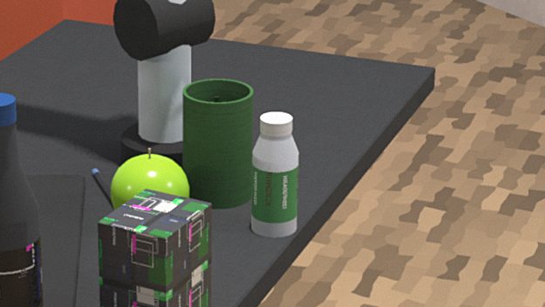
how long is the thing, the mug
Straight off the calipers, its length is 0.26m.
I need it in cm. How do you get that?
Actual span = 26.0 cm (from the question)
So the length is 26.0 cm.
